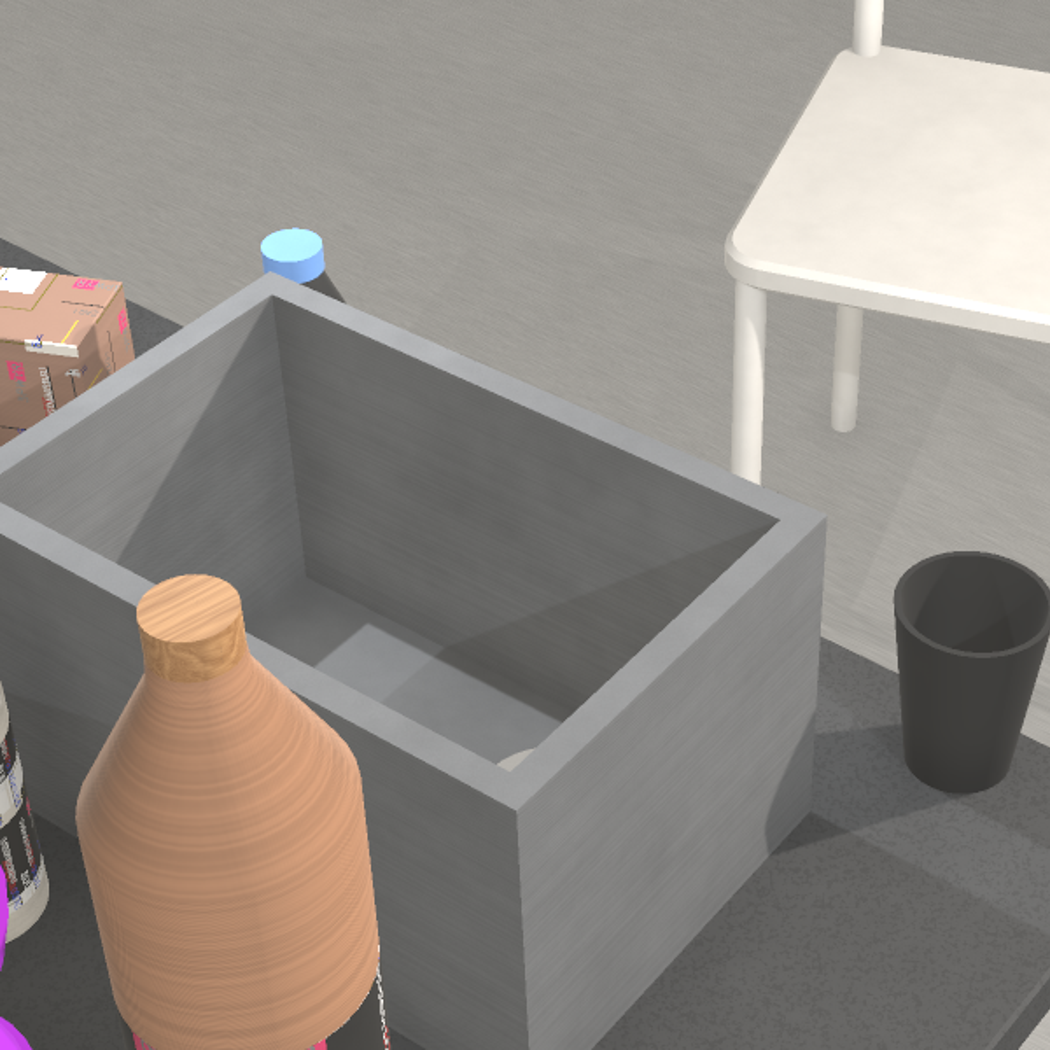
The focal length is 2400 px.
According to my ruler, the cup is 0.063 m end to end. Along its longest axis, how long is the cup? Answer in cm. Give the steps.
True size ~ 6.3 cm (given)
There's nothing to calculate: the length is 6.3 cm.
